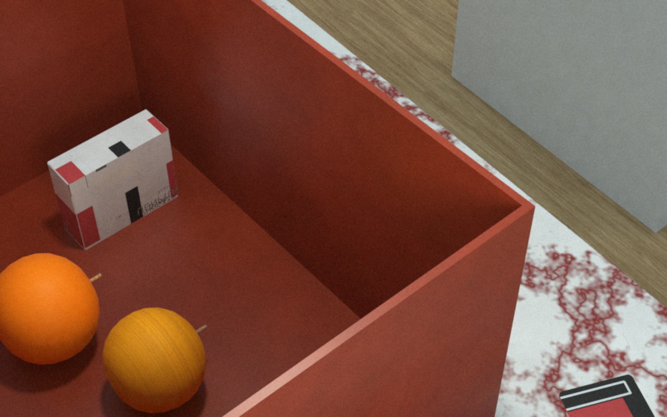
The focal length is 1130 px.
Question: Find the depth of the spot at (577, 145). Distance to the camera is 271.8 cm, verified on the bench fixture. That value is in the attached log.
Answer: 271.8 cm

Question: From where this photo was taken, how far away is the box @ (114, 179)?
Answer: approx. 102.5 cm

